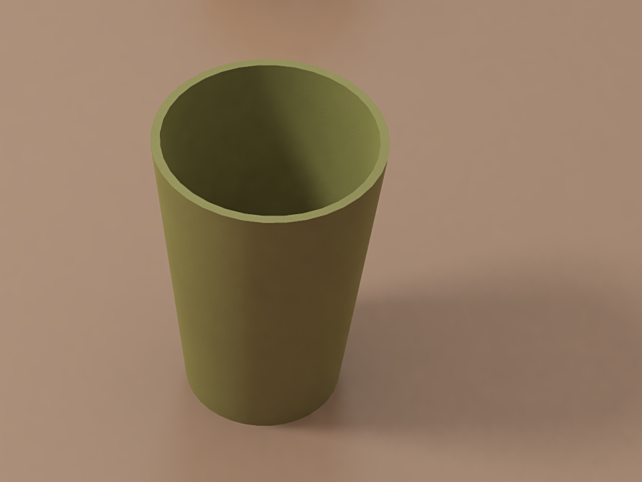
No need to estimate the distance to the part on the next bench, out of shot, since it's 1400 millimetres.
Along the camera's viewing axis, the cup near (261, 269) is 830 millimetres out.
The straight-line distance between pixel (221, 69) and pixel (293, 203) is 62 millimetres.
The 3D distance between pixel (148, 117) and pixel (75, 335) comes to 116 millimetres.
